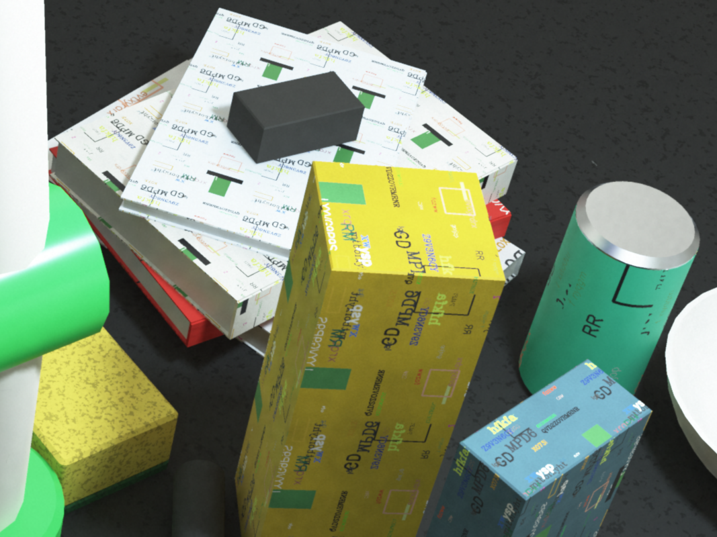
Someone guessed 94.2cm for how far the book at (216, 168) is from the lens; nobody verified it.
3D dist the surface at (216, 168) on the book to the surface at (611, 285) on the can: 21.8cm
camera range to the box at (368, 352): 79.3cm
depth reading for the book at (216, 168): 100.3cm
